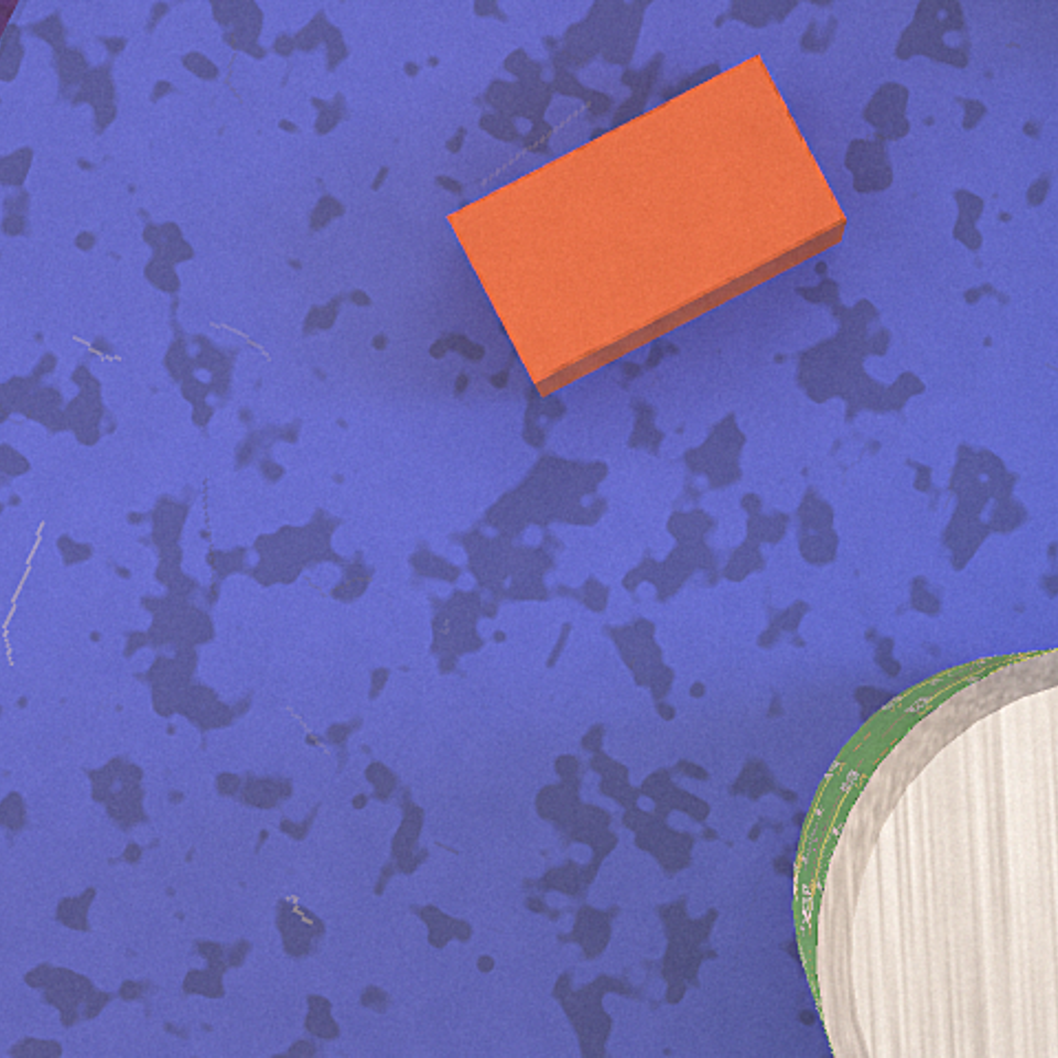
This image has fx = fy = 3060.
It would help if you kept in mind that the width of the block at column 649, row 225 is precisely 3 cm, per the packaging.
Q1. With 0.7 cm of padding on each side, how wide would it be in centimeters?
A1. 4.4 cm

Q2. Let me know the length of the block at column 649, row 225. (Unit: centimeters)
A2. about 5.1 cm

